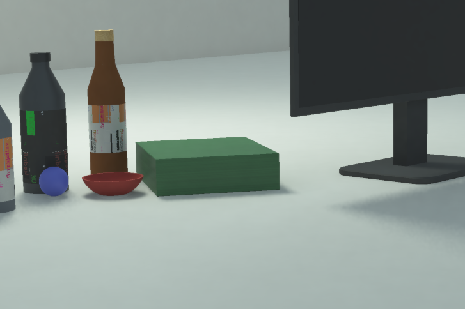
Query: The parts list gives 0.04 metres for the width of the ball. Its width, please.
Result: The stated value is 0.04 metres.
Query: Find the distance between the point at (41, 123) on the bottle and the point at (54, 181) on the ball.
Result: Straight line: 0.09 metres.
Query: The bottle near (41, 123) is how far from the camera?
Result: 1.58 metres.
